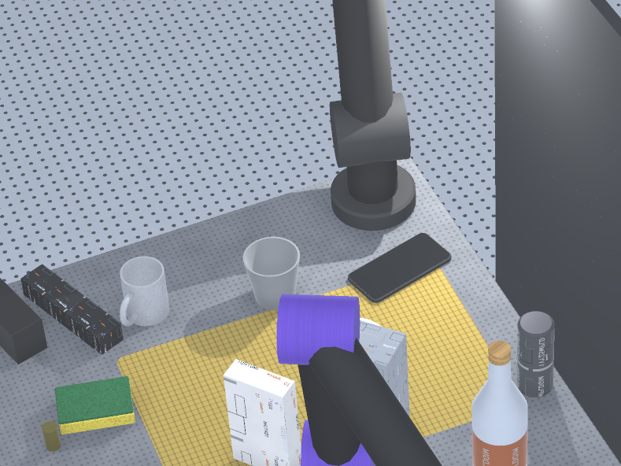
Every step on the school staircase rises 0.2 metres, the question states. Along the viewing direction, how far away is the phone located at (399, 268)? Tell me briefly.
Depth: 3.63 metres.
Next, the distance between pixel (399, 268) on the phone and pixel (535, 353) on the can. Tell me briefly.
roughly 0.35 metres
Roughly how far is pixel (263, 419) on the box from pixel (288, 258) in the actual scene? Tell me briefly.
About 0.39 metres.
